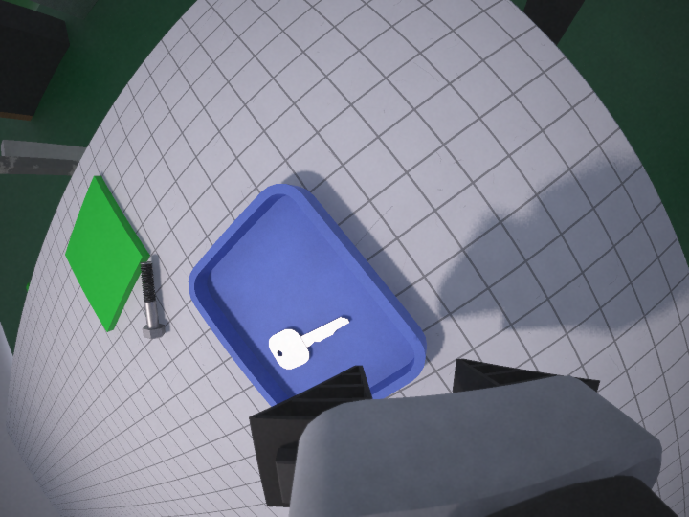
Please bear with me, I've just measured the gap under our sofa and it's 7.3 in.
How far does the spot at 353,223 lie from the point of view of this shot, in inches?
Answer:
6.7 in
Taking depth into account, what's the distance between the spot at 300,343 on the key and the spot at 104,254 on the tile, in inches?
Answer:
7.2 in
